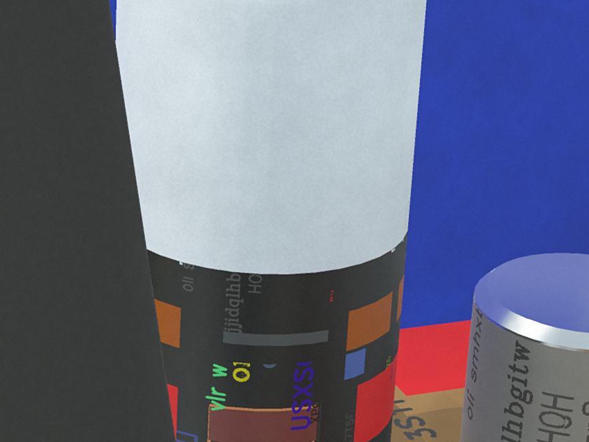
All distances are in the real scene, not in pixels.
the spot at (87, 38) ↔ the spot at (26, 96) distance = 1.5 centimeters.
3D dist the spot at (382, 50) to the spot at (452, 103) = 56.9 centimeters.
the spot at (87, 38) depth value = 29.1 centimeters.
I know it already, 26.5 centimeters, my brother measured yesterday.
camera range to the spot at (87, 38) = 26.5 centimeters.
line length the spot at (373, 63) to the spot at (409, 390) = 29.1 centimeters.
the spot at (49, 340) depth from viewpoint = 27 centimeters.
